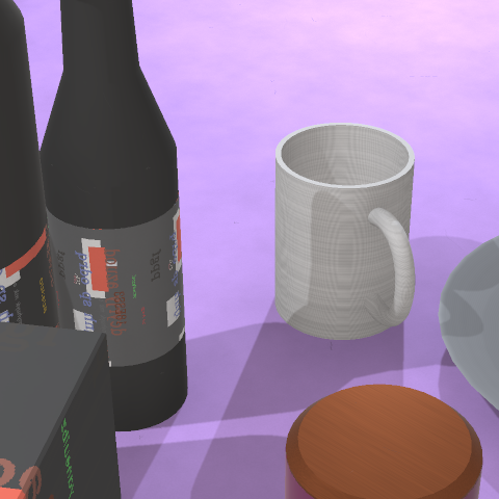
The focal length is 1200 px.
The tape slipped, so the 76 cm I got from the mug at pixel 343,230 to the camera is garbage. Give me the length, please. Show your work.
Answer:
Depth ≈ 65.3 cm
Opposite edges: (344, 123), (344, 339)
Size in pixels = 339 − 123 = 216 px
Actual size = depth × size in pixels ÷ focal length = 65.3 × 216 ÷ 1200 = 11.8 cm
